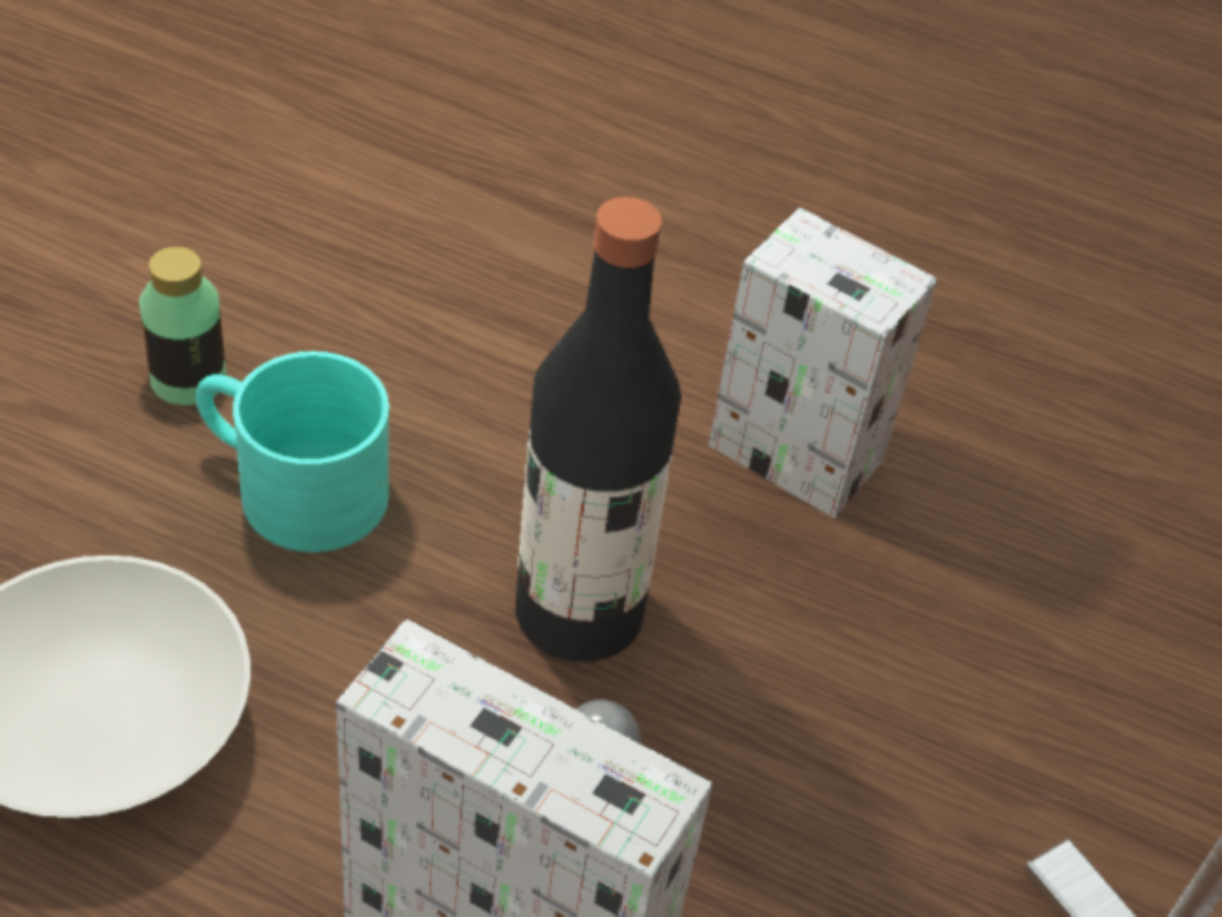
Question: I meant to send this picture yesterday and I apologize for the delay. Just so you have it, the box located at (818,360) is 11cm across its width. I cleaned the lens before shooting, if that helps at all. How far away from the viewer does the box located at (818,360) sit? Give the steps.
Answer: Physical span ≈ 11.0 cm (given)
Opposite edges: (729, 336), (903, 389)
Span in pixels = √((903 − 729)² + (389 − 336)²) = 182 px
Focal length ≈ 1830 px
Depth = focal length × physical span ÷ span in pixels = 1830 × 11.0 ÷ 182 = 110.6 cm
